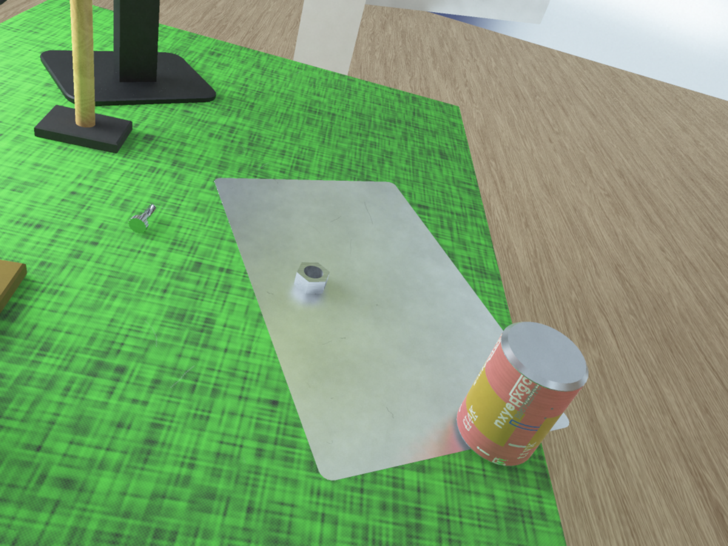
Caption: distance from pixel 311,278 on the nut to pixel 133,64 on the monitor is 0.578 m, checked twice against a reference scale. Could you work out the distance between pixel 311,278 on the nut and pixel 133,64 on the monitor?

0.578 m

